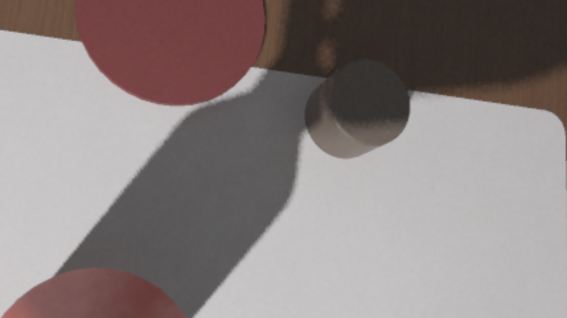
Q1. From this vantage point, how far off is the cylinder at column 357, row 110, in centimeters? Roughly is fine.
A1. ~30 cm.

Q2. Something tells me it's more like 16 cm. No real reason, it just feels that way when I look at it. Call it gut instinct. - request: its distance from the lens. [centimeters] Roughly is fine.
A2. ~30 cm.

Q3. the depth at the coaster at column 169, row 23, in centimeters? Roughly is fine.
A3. ~31 cm.

